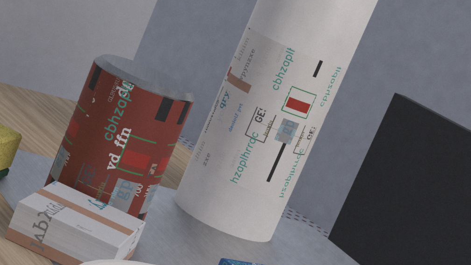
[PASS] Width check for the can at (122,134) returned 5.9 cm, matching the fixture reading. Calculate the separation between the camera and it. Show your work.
True size = 5.9 cm (given)
Endpoints: (71, 117), (170, 156)
Size in the image = √((170 − 71)² + (156 − 117)²) = 106 px
Focal length ≈ 1130 px
Distance = focal length × true size / size in the image = 1130 × 5.9 / 106 = 62.9 cm
